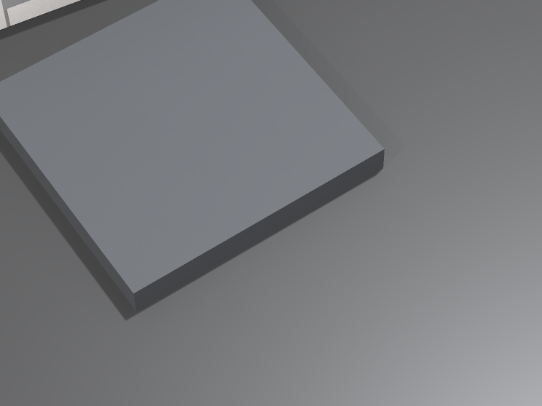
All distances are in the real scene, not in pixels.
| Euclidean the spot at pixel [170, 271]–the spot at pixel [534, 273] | 0.078 metres. |
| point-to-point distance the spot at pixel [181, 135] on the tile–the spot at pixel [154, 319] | 0.044 metres. |
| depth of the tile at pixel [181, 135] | 0.39 metres. |
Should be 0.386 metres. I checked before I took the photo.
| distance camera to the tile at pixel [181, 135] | 0.386 metres. |
